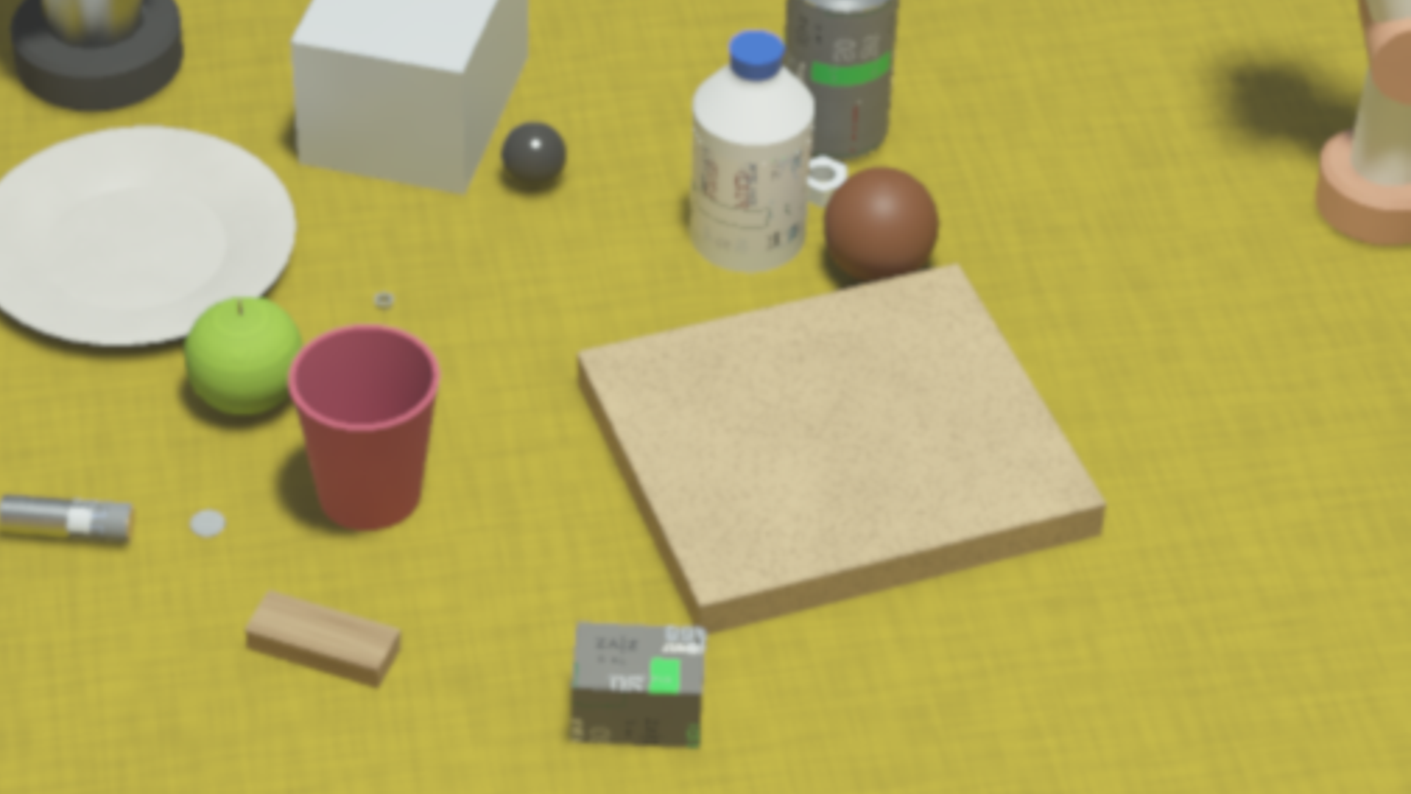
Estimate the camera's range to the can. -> Roughly 6.6 ft
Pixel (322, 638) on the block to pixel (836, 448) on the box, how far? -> Roughly 1 ft
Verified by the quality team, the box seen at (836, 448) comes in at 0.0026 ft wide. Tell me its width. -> I think there's been a mix-up: it looks like 0.8 ft, not 0.0026 ft.
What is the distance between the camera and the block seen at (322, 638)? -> Roughly 5.9 ft
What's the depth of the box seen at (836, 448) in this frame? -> Roughly 6.1 ft
